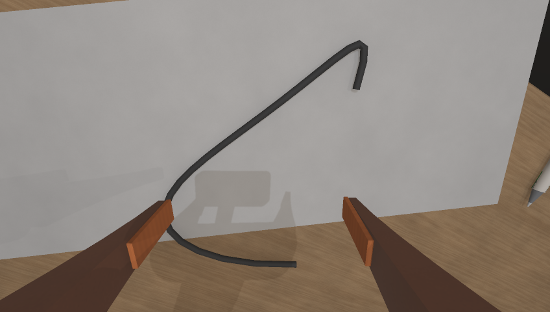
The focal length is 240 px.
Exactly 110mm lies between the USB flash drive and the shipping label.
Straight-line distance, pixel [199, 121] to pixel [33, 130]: 148mm.
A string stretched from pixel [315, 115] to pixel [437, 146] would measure 130mm.
